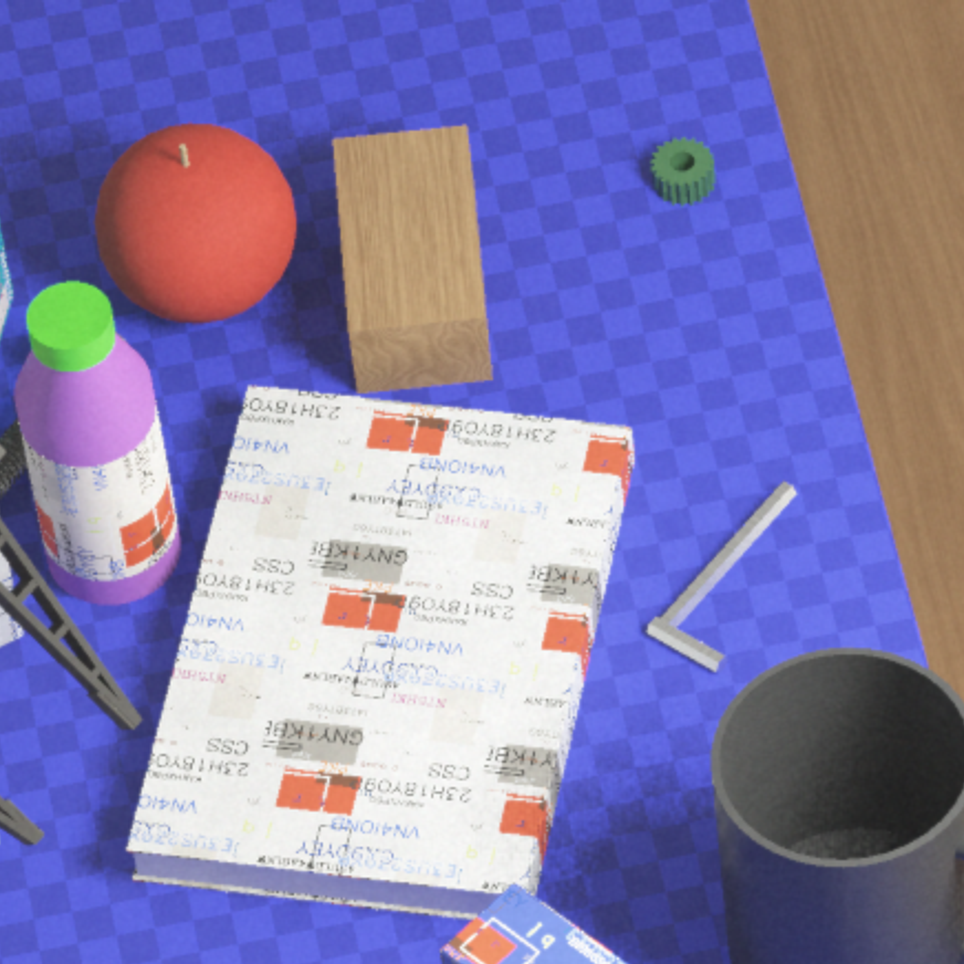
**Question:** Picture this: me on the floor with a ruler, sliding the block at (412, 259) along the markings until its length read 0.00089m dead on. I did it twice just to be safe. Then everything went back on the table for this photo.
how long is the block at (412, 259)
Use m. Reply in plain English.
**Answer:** It looks closer to 0.1m, so I'd double-check that 0.00089m.

